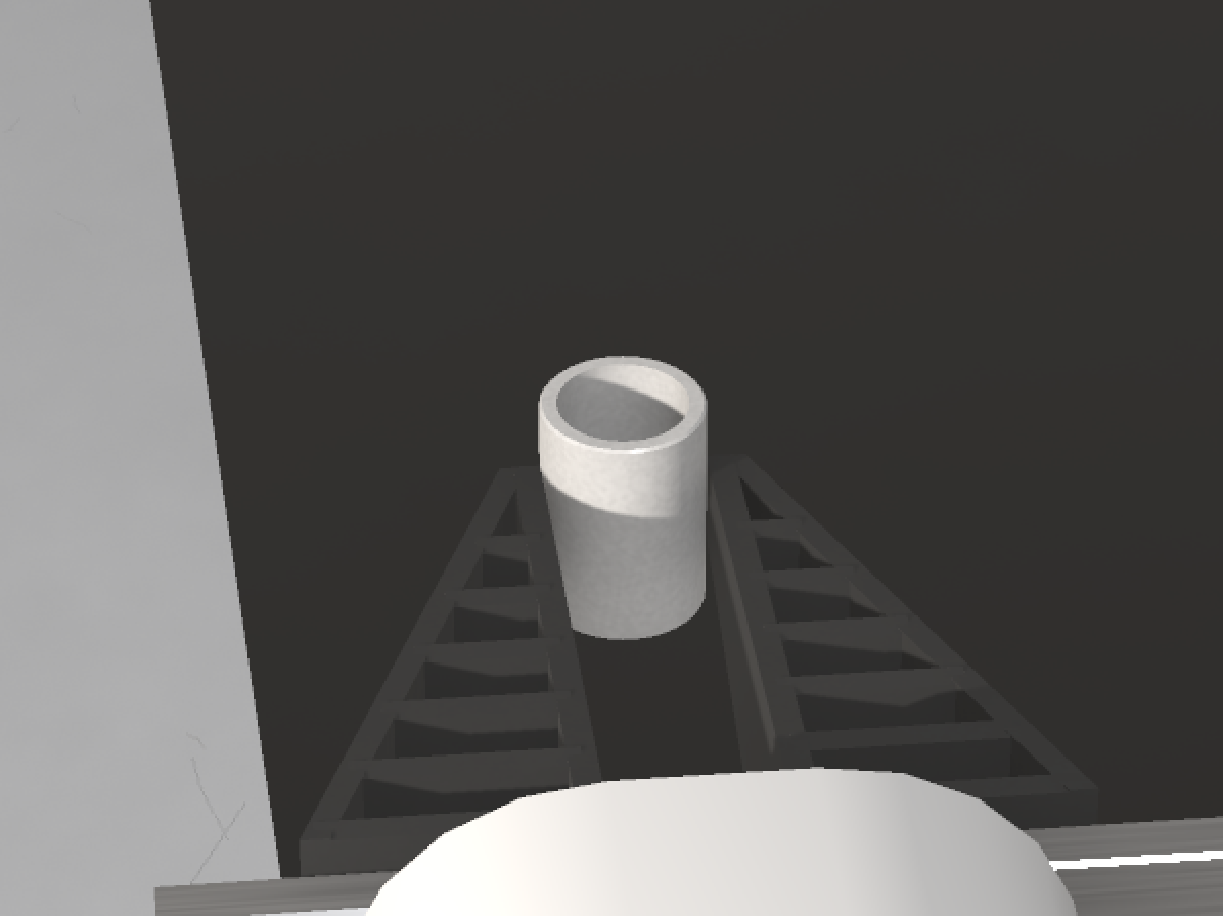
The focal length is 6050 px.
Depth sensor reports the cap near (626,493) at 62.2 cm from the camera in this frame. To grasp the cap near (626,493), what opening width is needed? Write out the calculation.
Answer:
Depth = 62.2 cm (given)
Endpoints: (547, 497), (704, 497)
Apparent size = 704 - 547 = 157 px
Real size = depth × apparent size / focal length = 62.2 × 157 / 6050 = 1.6 cm
